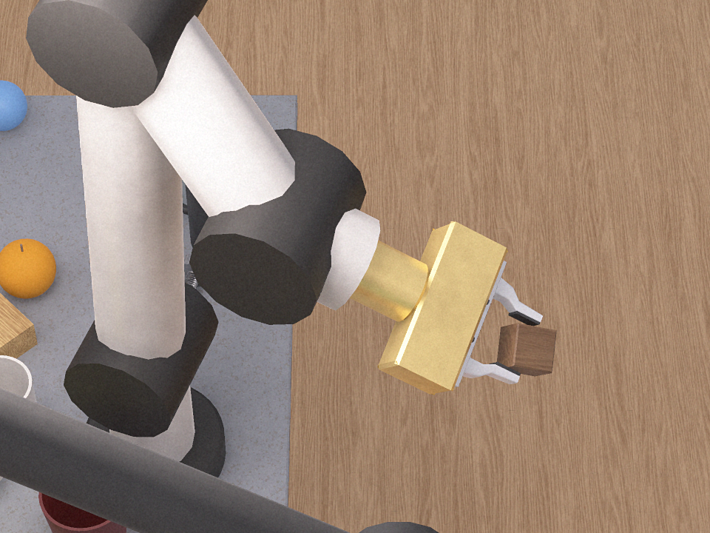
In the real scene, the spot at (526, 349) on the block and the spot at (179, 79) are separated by 1.2 feet, point to point.
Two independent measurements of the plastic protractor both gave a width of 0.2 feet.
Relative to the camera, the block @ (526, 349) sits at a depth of 5.5 feet.
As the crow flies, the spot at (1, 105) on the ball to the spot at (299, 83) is 4.1 feet.
